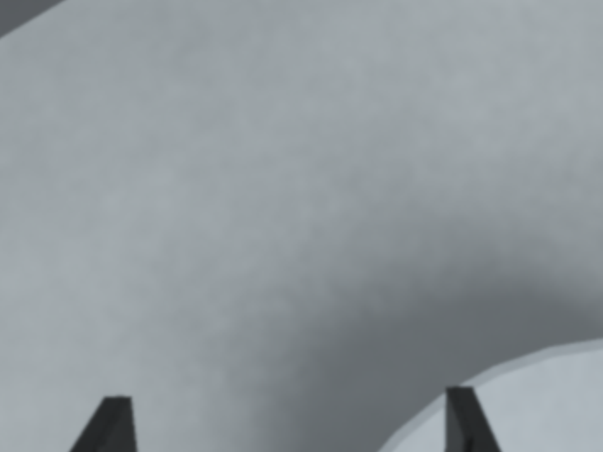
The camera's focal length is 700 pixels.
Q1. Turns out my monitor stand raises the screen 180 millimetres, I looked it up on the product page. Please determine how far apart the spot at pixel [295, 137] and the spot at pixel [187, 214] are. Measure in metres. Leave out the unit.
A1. 0.06

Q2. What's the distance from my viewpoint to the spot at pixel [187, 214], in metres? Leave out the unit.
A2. 0.318

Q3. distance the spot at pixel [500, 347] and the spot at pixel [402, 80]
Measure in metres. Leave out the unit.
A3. 0.133

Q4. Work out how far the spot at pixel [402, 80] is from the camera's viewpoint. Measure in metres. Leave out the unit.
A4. 0.322

